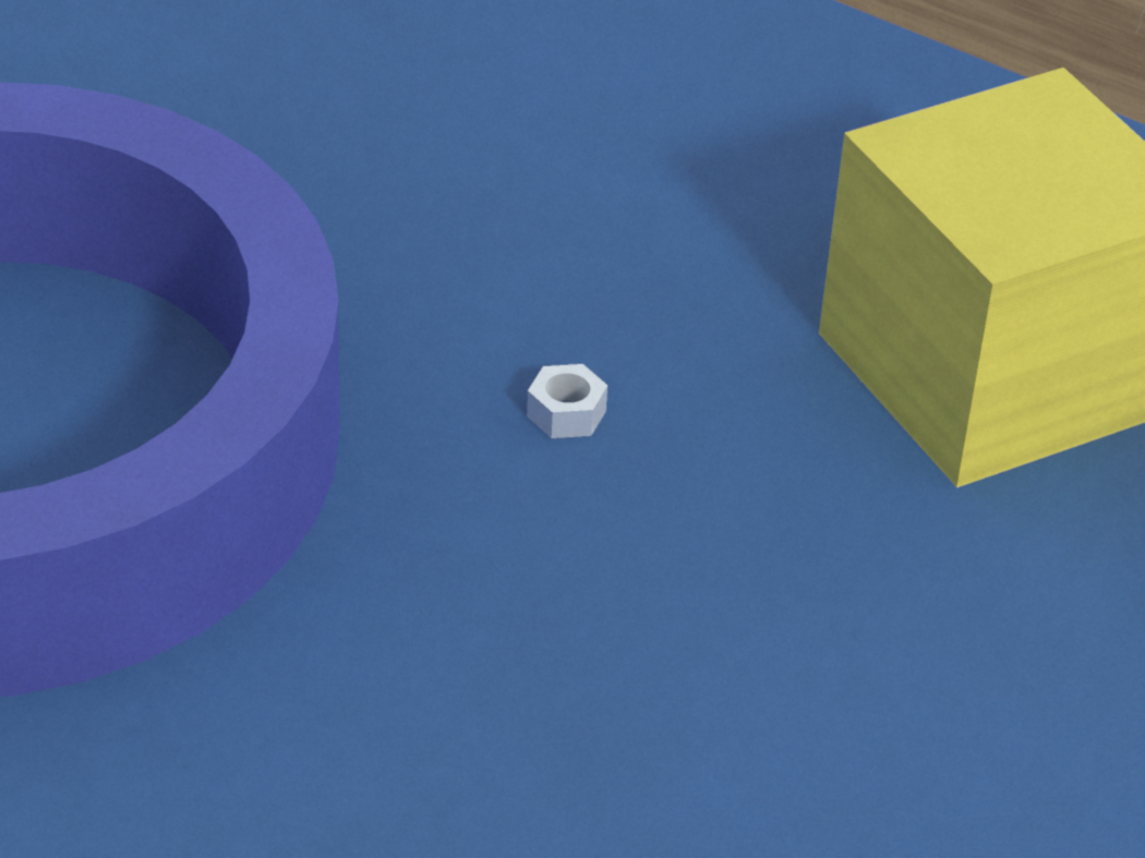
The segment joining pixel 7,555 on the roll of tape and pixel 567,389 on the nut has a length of 0.093 metres.
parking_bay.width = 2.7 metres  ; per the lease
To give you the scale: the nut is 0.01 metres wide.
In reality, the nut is 0.01 metres wide.
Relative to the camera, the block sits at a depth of 0.366 metres.
